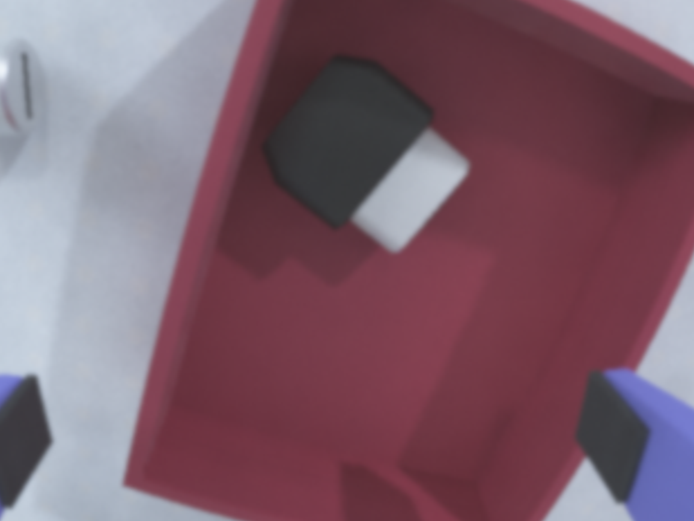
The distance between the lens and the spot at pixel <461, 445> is 5.4 inches.
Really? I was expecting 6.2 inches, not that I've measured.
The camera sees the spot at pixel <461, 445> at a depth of 5.4 inches.
